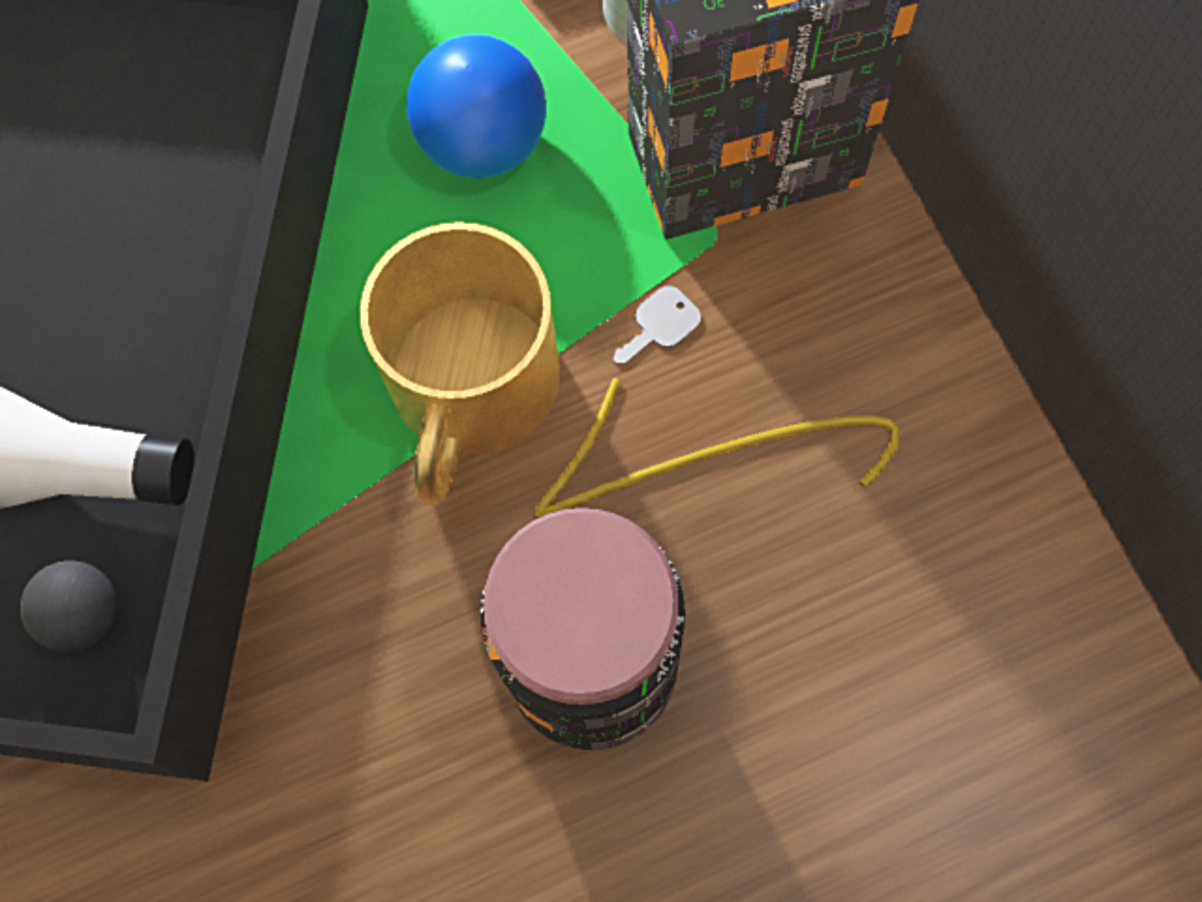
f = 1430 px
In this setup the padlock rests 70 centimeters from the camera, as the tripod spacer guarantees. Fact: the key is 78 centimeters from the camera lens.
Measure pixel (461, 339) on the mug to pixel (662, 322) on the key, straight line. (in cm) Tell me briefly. 11 centimeters
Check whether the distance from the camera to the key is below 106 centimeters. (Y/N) Y
